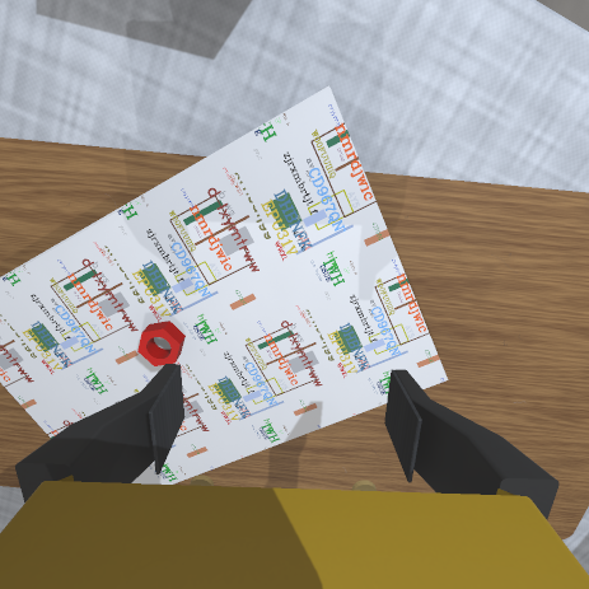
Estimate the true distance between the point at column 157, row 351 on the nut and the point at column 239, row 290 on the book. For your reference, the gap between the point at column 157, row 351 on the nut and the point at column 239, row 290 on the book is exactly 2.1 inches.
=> 2.1 inches.
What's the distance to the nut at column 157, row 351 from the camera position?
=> 7.2 inches.
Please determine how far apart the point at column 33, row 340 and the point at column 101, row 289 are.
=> 2 inches.
